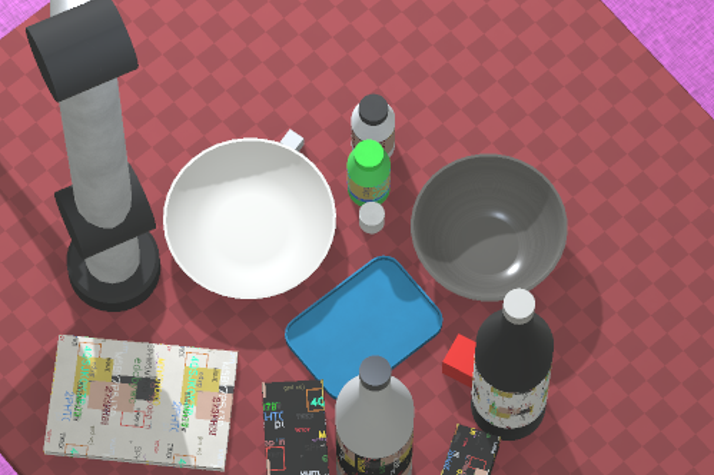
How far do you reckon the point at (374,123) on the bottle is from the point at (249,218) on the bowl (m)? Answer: about 0.17 metres
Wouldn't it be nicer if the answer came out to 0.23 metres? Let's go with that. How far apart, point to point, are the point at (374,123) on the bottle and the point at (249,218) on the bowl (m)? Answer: about 0.17 metres
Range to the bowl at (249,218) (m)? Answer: about 4.17 metres
